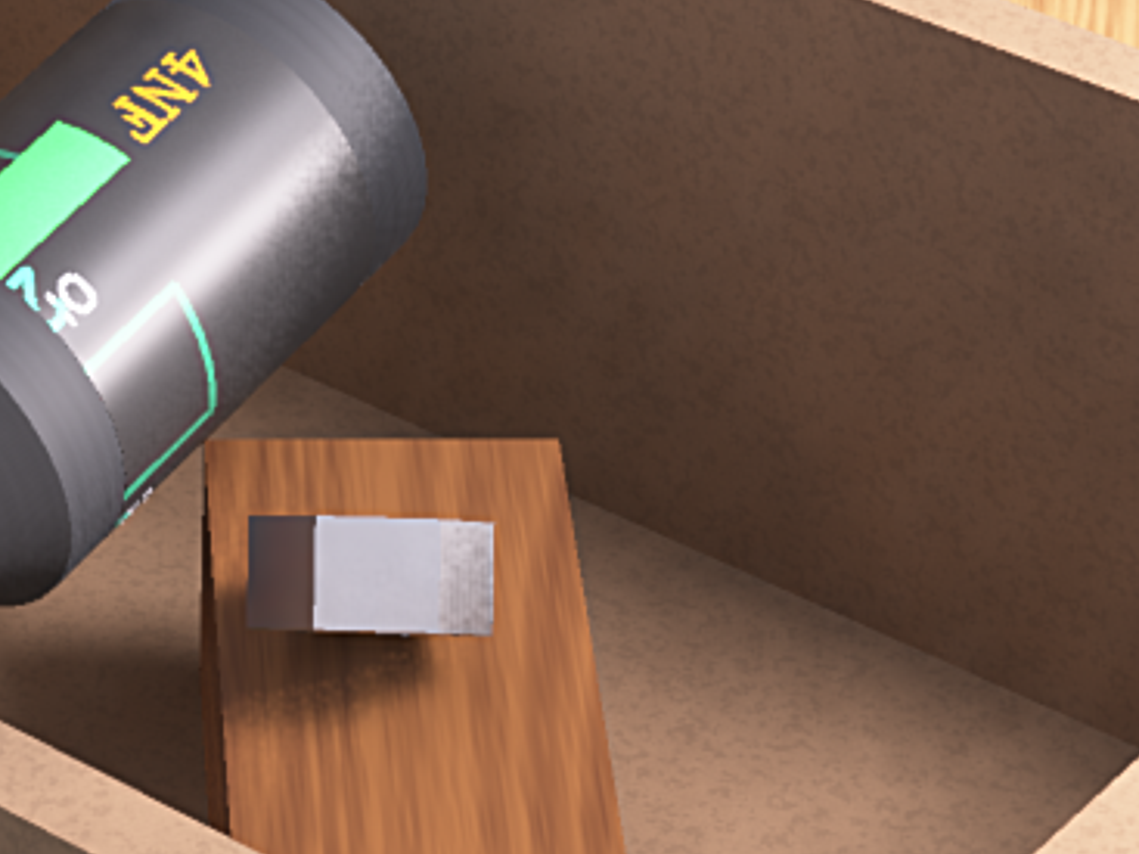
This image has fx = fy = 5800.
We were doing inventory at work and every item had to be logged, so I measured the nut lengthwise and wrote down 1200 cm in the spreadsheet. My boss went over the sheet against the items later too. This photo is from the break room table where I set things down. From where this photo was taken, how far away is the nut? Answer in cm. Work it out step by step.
1200 cm can't be right, so I'll go by the picture.
True size ≈ 3.6 cm
Edge pixels: (251, 571), (493, 579)
Size in pixels = √((493 - 251)² + (579 - 571)²) = 242 px
Depth = focal length × true size / size in pixels = 5800 × 3.6 / 242 = 86.3 cm
